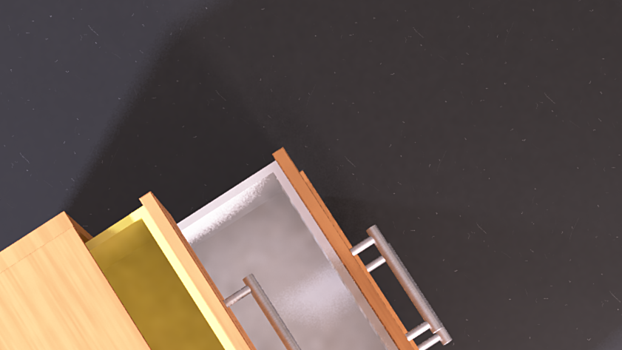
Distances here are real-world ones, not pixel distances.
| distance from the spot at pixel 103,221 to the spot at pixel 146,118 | 0.12 metres. |
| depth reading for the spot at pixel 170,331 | 2.53 metres. |
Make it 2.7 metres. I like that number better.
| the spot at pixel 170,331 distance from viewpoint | 2.53 metres. |
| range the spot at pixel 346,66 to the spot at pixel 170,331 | 0.5 metres. |
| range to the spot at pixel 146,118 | 2.92 metres. |
